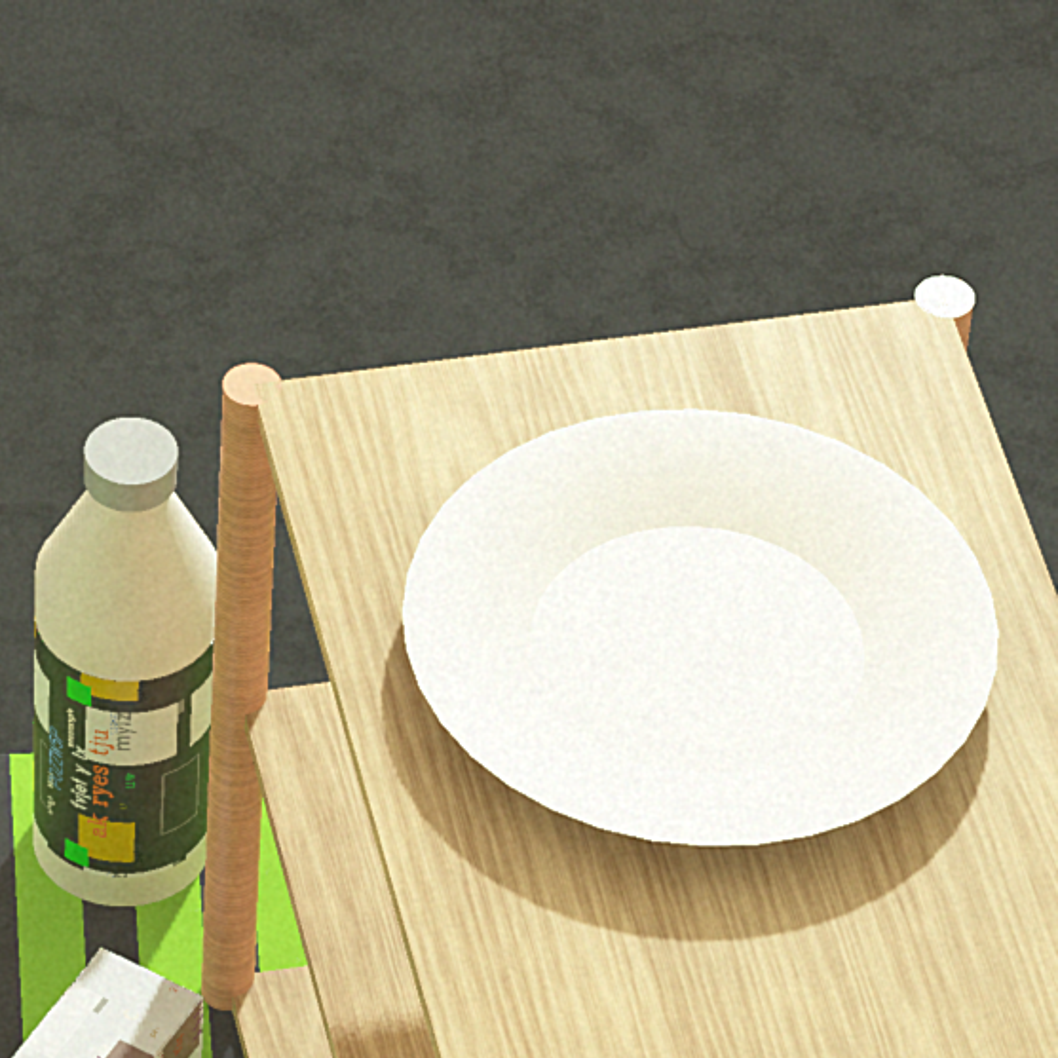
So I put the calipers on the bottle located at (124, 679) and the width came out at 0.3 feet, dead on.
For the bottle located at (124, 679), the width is 0.3 feet.
